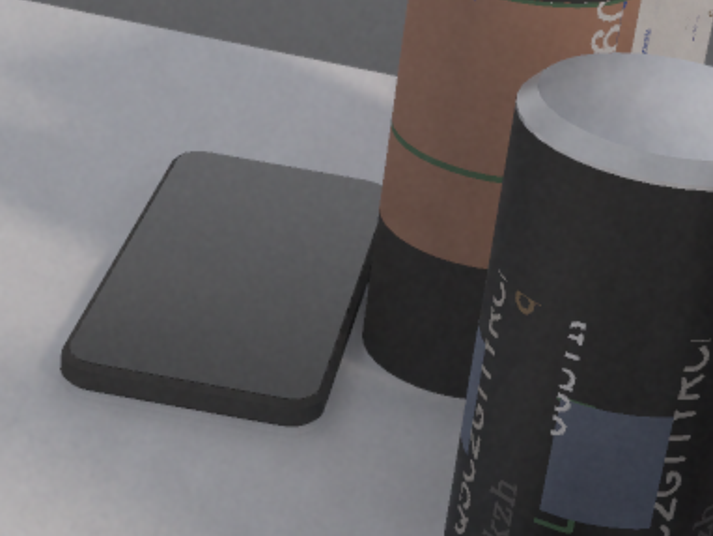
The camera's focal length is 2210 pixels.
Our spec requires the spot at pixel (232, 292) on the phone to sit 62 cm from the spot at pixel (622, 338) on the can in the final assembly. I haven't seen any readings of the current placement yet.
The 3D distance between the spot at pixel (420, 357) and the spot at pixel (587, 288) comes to 14 cm.
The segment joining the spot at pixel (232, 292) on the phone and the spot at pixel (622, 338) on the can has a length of 18 cm.
